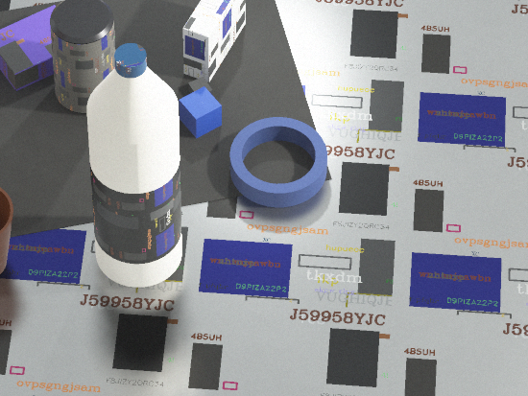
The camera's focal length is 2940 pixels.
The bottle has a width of 9 centimeters.
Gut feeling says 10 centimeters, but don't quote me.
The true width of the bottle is 9 centimeters.
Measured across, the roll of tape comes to 10 centimeters.
